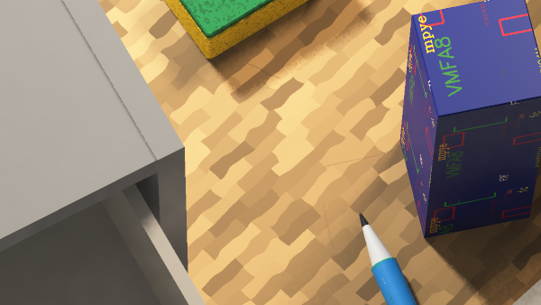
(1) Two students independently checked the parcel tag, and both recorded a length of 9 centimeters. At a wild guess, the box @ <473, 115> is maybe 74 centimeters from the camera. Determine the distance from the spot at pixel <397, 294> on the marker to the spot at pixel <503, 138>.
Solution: approx 15 centimeters
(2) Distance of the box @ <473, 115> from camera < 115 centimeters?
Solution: No
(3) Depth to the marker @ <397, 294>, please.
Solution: Maybe 262 centimeters.
